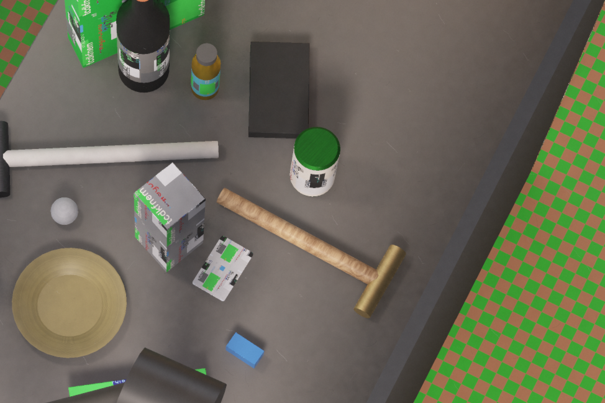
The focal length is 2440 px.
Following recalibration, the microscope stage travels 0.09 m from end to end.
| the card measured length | 0.08 m. |
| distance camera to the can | 3.46 m. |
